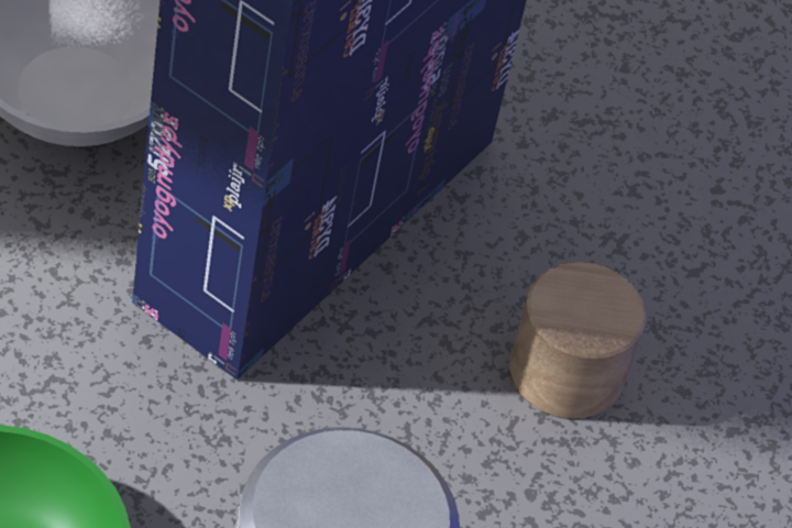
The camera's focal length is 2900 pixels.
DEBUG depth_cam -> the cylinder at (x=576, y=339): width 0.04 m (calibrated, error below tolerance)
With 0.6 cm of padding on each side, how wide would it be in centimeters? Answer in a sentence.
That would be 5.2 cm.

